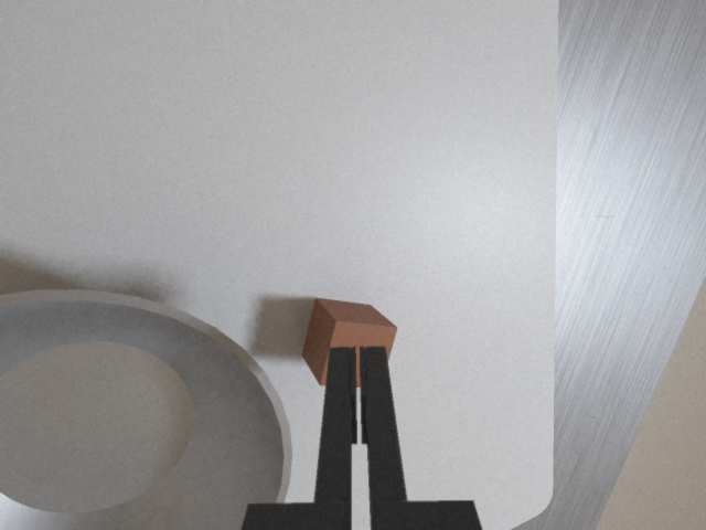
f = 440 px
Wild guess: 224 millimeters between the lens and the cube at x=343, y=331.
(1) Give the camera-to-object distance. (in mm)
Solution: Somewhere near 164 millimeters.
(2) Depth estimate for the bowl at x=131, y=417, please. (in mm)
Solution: About 166 millimeters from the camera.
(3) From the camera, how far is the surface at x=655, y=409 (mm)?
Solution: It's about 1571 millimeters away.
